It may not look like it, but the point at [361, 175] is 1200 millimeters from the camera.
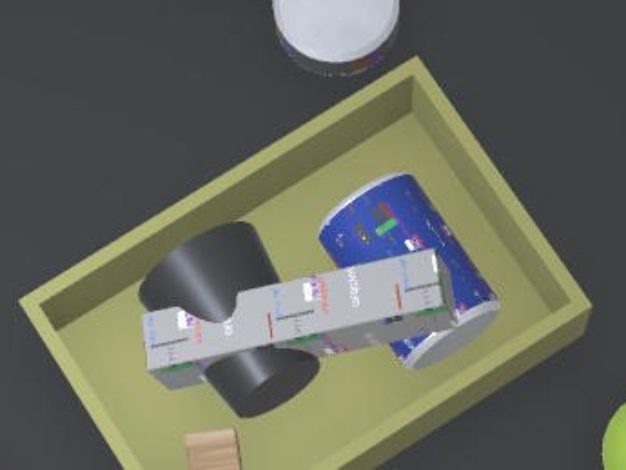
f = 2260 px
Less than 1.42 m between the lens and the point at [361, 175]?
Yes

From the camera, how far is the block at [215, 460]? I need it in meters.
Seen from the camera, the block at [215, 460] lies at a depth of 1.13 m.

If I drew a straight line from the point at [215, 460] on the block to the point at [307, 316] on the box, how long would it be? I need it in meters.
The direct distance between the point at [215, 460] on the block and the point at [307, 316] on the box works out to 0.09 m.

